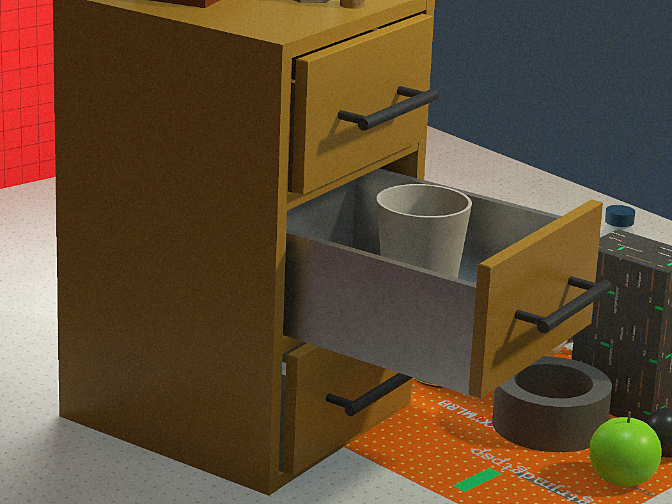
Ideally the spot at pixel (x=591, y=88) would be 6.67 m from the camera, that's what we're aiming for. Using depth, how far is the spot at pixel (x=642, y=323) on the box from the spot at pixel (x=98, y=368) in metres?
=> About 0.52 m
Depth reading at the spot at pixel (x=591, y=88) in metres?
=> About 6.2 m
